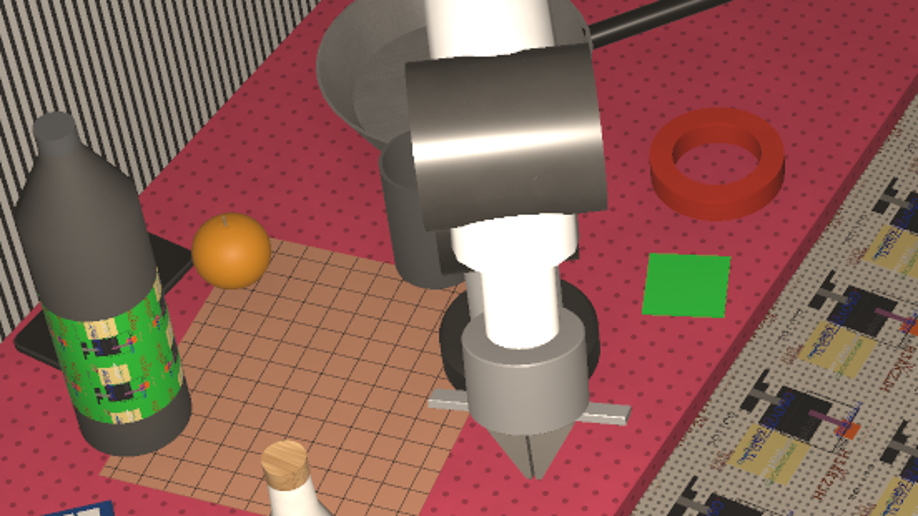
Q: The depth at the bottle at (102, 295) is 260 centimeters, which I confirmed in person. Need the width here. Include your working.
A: Depth = 260.0 cm (your figure)
Edges: (40, 299), (155, 266)
Size in pixels = sqrt((155 - 40)**2 + (299 - 266)**2) = 120 px
Focal length ~ 2710 px
Physical size = depth * size in pixels / focal length = 260.0 * 120 / 2710 = 11.5 cm
